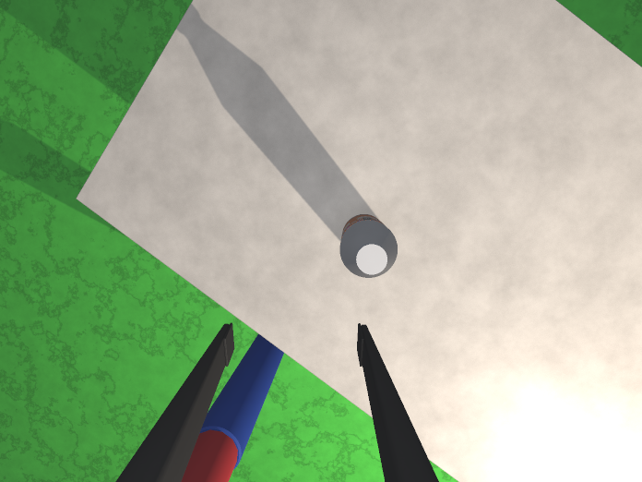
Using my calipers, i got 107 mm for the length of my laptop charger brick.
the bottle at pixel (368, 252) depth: 330 mm
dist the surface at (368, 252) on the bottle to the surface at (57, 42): 1468 mm
